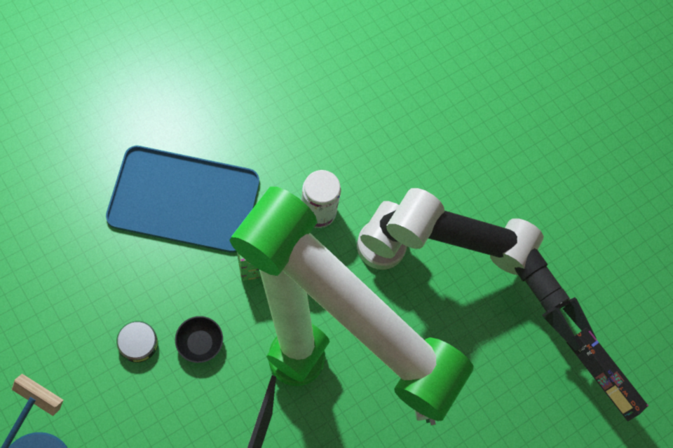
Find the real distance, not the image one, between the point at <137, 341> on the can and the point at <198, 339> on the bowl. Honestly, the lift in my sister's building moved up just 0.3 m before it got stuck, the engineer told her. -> 0.13 m
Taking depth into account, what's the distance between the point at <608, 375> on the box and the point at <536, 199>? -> 0.48 m
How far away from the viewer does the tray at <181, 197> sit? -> 2.12 m
